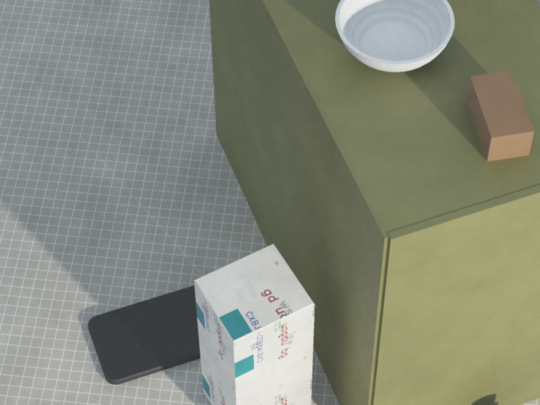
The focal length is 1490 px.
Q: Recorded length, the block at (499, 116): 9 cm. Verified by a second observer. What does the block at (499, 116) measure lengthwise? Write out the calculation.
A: Real span = 9.0 cm (given)
There's nothing to calculate: the length is 9.0 cm.
